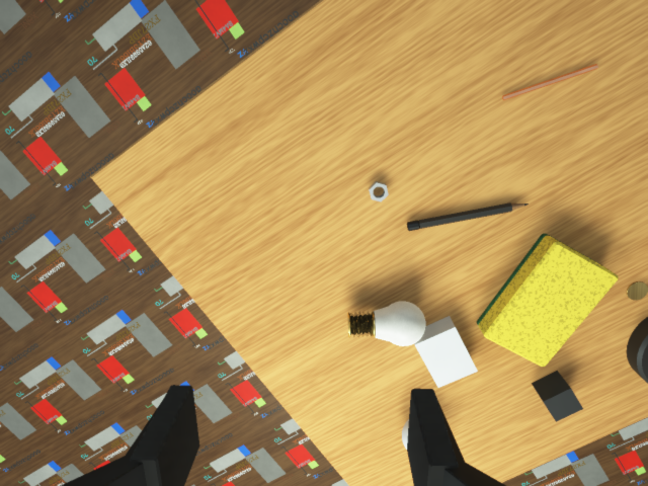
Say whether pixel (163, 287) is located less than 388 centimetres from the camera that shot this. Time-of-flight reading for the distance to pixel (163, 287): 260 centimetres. Yep
